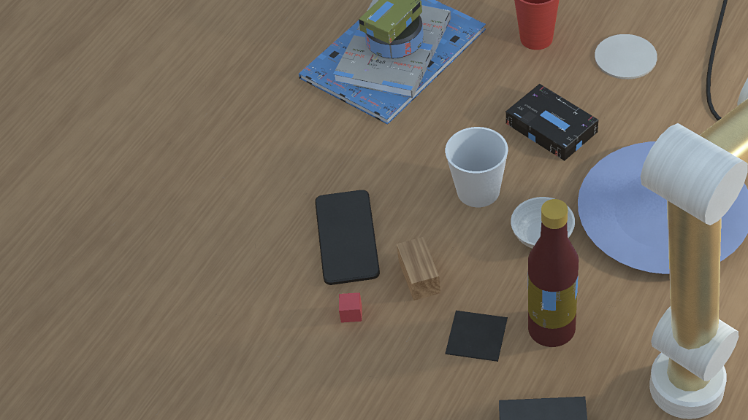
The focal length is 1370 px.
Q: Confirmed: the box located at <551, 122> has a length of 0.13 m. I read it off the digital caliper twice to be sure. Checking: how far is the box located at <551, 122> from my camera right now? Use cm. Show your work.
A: Actual span = 13.0 cm (given)
Edges: (519, 100), (585, 142)
Apparent span = √((585 - 519)² + (142 - 100)²) = 78 px
Distance = focal length × actual span / apparent span = 1370 × 13.0 / 78 = 228.3 cm
